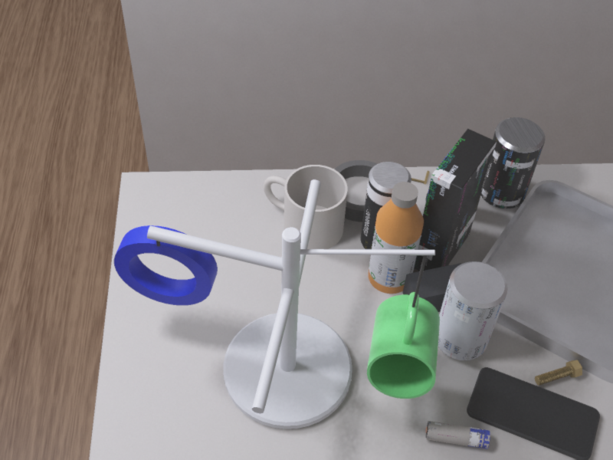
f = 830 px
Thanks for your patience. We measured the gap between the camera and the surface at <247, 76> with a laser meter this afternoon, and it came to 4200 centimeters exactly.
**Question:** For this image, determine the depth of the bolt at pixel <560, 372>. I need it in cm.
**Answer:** The camera is 100.1 centimeters from the bolt at pixel <560, 372>.

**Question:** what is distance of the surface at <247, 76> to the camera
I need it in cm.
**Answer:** About 143 centimeters, going by the photo. Is 4200 centimeters a typo?

